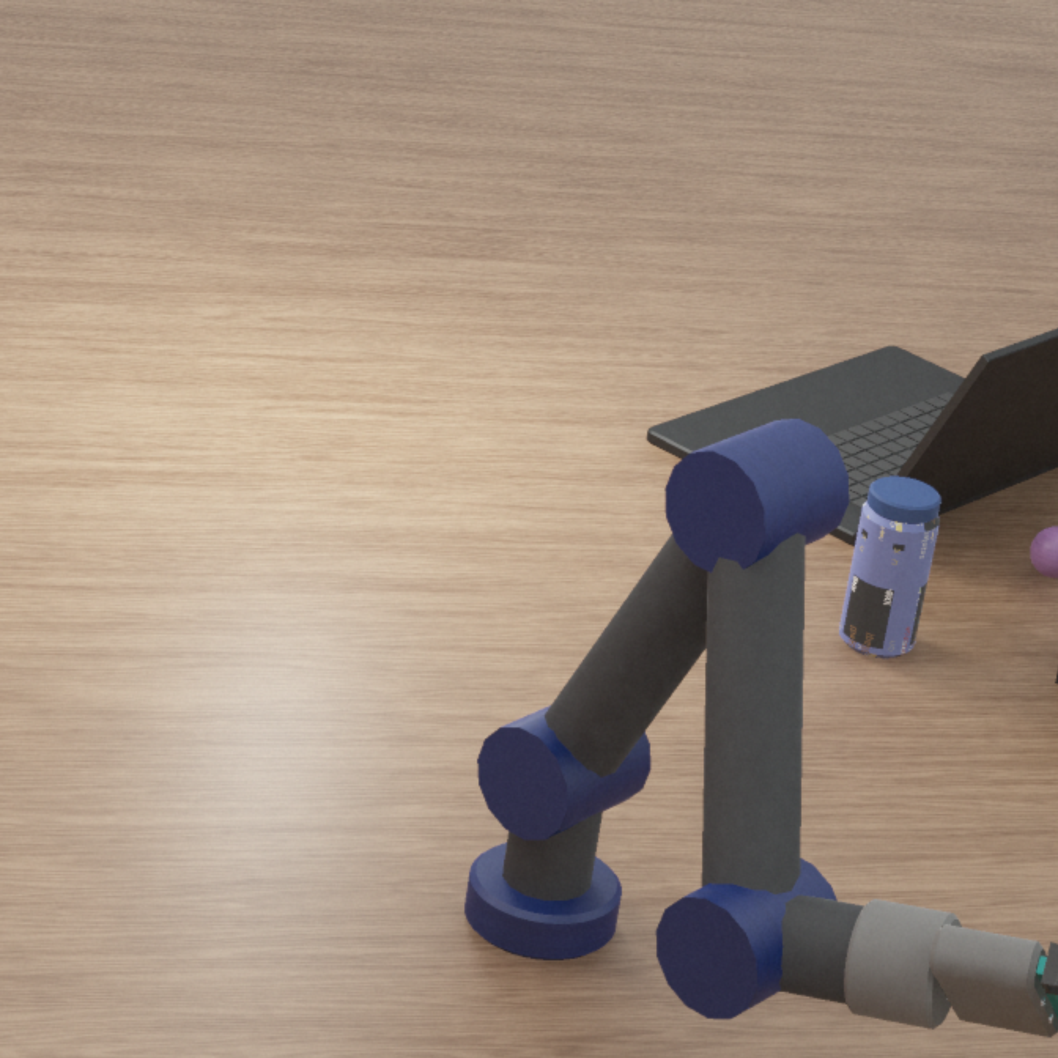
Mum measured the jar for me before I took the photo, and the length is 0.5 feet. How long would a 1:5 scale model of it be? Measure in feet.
0.1 feet
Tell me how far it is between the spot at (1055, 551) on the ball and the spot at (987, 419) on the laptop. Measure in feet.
0.4 feet
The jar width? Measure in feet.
0.2 feet
